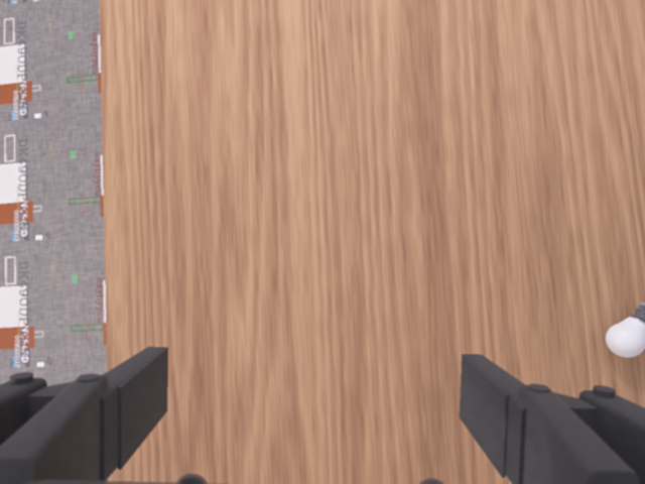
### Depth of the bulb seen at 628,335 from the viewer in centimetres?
The bulb seen at 628,335 is at a depth of 40.5 cm.

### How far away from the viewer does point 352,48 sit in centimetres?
Seen from the camera, point 352,48 lies at a depth of 48.3 cm.

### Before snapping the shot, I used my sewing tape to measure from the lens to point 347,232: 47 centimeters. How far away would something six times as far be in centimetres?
That comes to 282 cm.

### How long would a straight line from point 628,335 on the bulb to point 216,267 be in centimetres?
Measured point to point, point 628,335 on the bulb and point 216,267 are 38.9 cm apart.

